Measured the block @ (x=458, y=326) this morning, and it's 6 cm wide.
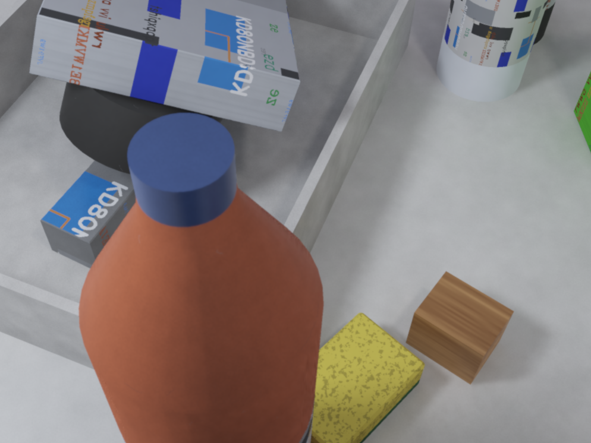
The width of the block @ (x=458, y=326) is 6 cm.
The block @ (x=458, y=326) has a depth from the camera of 55 cm.
